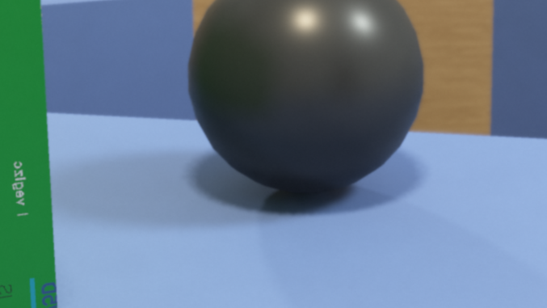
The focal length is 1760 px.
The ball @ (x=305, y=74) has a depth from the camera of 11.7 inches.
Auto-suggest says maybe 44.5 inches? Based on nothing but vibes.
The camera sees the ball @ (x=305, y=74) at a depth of 11.7 inches.
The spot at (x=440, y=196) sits 12.6 inches from the camera.
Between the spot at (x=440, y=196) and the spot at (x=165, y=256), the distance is 2.2 inches.
